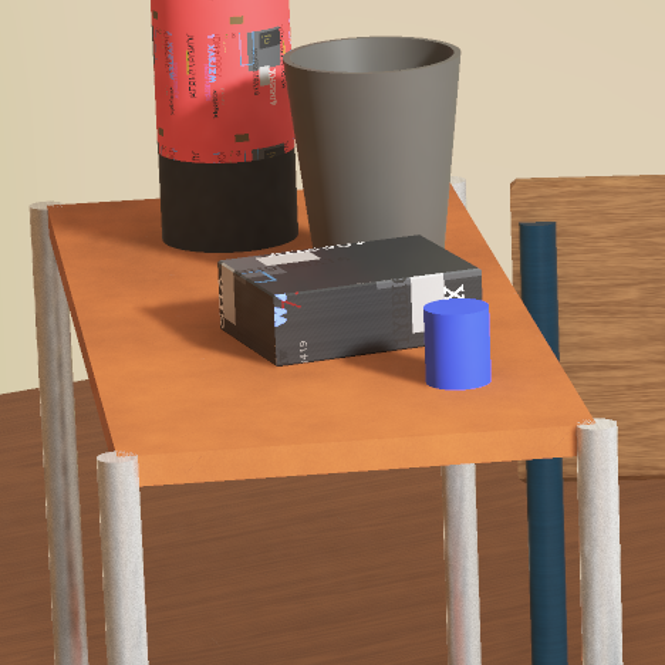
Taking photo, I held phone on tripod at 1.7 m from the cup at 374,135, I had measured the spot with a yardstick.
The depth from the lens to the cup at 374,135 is 1.7 m.
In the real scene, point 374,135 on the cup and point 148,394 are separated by 0.14 m, point to point.
